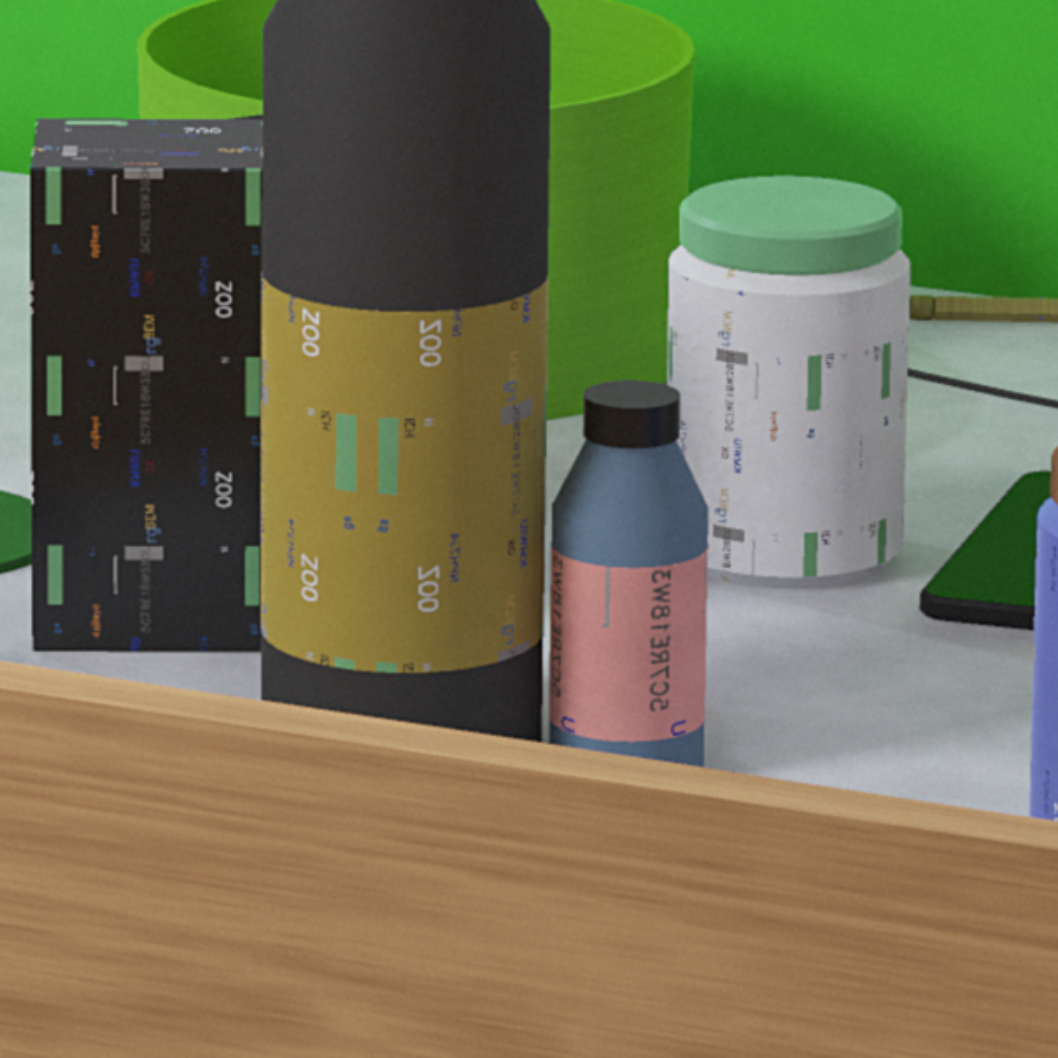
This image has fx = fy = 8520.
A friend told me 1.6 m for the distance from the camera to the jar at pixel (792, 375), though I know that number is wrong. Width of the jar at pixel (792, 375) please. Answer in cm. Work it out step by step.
Depth ≈ 281.8 cm
Edges: (668, 379), (907, 385)
Span in the image = √((907 - 668)² + (385 - 379)²) = 239 px
Actual span = depth × span in the image / focal length = 281.8 × 239 / 8520 = 7.9 cm
